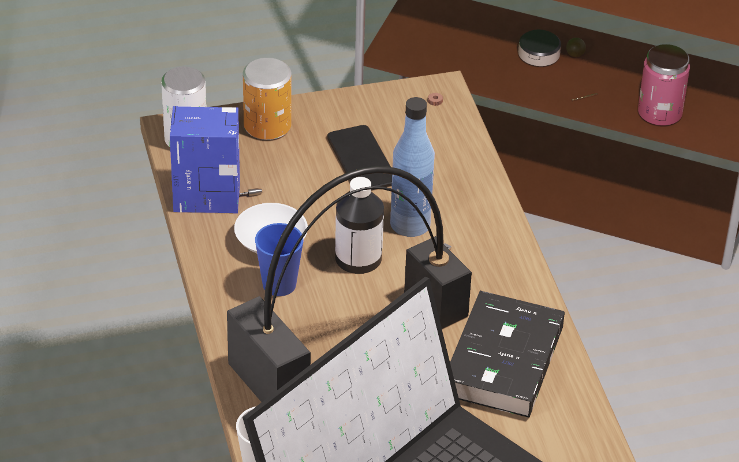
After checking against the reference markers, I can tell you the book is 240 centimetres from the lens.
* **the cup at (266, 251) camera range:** 249 centimetres
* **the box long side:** 13 centimetres
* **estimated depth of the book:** 240 centimetres
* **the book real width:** 10 centimetres
